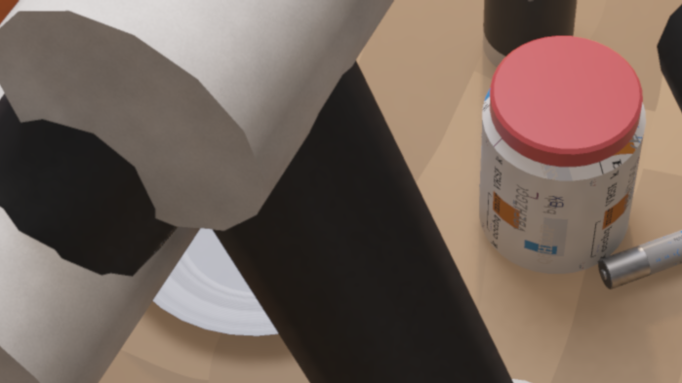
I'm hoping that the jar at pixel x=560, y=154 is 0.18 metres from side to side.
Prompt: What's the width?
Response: 0.085 metres

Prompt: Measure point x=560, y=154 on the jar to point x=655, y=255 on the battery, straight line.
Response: 0.112 metres

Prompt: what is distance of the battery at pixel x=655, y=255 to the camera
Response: 0.932 metres

